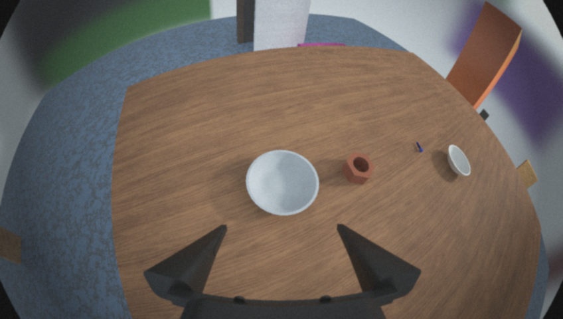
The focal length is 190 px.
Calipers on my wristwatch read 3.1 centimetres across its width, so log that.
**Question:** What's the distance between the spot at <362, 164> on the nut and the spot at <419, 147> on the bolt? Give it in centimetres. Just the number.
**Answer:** 15.7

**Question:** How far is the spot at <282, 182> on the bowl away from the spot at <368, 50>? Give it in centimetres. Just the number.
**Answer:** 60.4

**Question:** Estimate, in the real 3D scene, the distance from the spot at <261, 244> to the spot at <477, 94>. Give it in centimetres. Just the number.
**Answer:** 148

